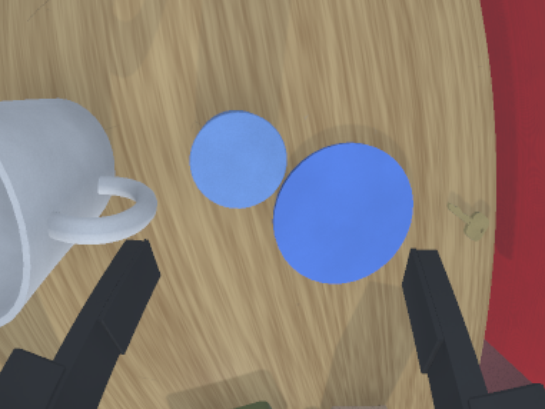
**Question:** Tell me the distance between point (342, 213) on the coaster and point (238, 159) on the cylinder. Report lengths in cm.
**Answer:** 8.7 cm

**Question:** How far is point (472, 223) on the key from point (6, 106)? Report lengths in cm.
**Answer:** 30.7 cm

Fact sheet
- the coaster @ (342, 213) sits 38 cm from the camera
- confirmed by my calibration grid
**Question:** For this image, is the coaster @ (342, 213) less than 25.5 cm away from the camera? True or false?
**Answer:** false

